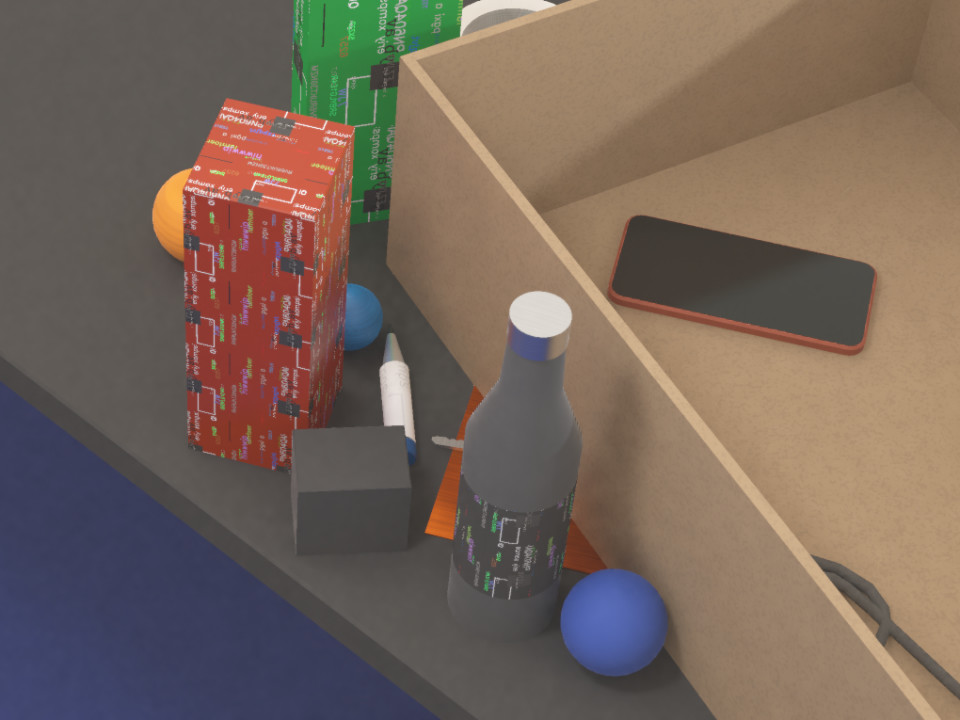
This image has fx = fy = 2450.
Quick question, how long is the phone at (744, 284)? 0.16 m.
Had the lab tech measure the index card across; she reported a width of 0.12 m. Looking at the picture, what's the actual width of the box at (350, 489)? 0.07 m.
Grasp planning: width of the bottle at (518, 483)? 0.06 m.
